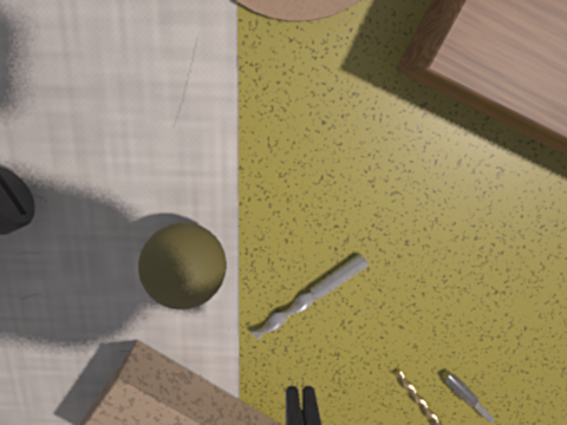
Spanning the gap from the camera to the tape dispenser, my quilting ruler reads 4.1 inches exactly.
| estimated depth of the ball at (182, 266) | 7 inches |
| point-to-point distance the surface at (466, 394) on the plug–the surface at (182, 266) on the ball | 7 inches |
